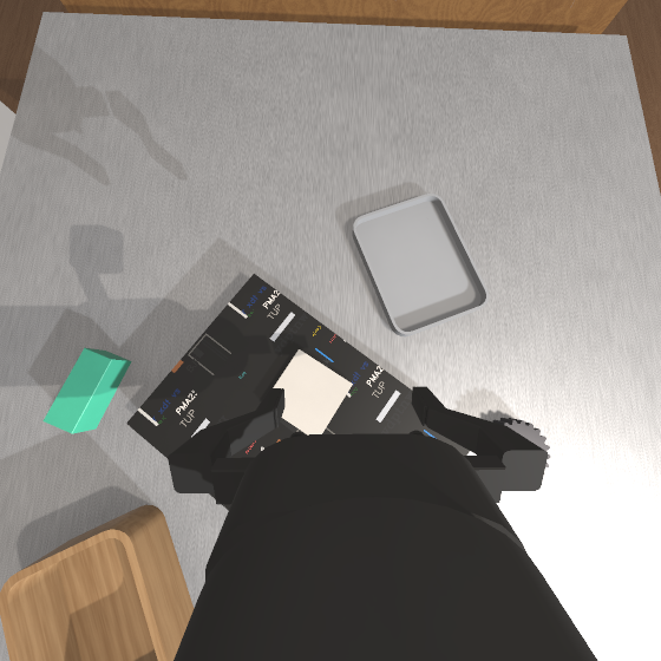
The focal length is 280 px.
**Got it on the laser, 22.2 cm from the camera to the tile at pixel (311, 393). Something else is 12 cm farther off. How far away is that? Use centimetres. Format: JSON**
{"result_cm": 34.2}

